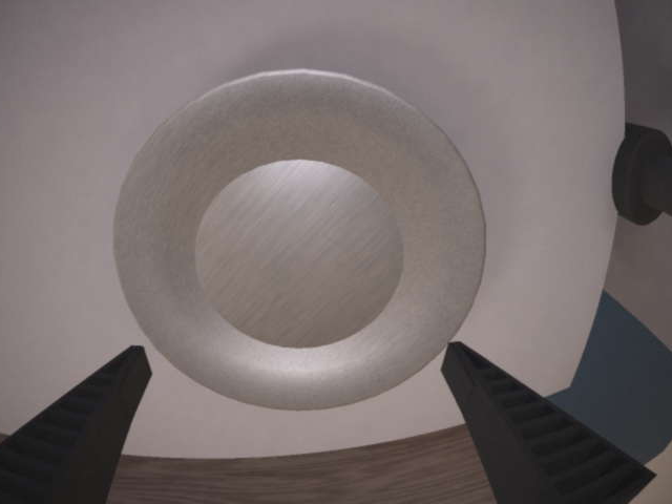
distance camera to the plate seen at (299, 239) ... 22.5 centimeters
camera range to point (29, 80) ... 15.6 centimeters
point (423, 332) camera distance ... 25.1 centimeters
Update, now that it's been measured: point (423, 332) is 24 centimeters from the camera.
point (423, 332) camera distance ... 24 centimeters
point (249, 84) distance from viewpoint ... 15.6 centimeters
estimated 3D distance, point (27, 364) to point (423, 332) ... 39.8 centimeters
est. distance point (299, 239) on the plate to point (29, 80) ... 22.7 centimeters
